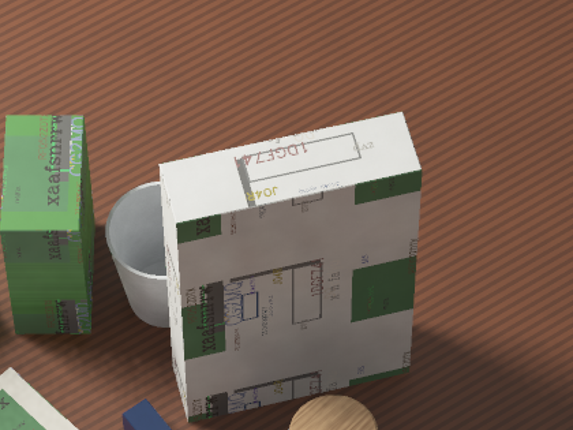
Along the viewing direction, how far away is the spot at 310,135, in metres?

2.33

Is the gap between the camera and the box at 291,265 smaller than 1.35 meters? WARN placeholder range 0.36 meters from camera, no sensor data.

nope

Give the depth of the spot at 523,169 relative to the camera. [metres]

2.68

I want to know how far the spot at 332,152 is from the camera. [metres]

2.32

